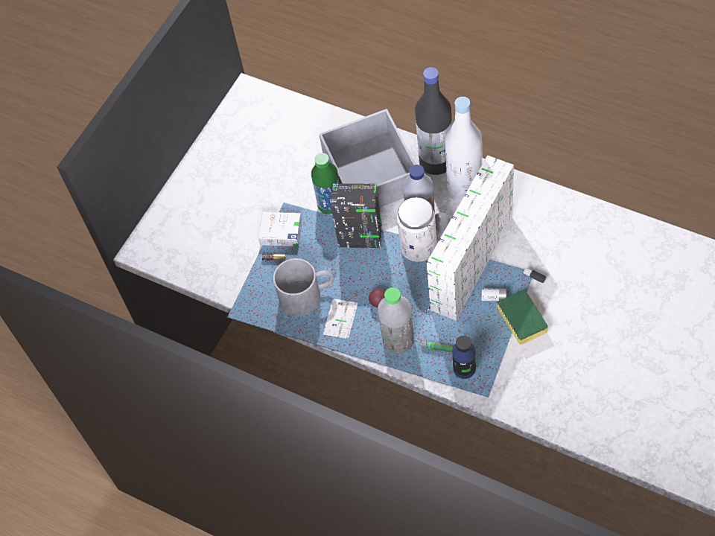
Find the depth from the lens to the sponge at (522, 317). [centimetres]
256cm.
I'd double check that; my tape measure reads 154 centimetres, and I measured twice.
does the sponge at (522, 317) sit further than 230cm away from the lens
No.
